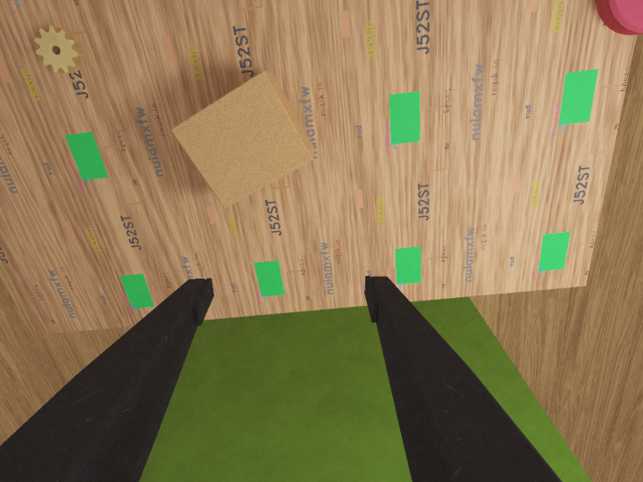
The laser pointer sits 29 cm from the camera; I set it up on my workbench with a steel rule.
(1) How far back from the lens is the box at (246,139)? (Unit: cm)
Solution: 32.8
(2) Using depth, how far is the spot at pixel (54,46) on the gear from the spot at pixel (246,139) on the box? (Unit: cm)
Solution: 21.7
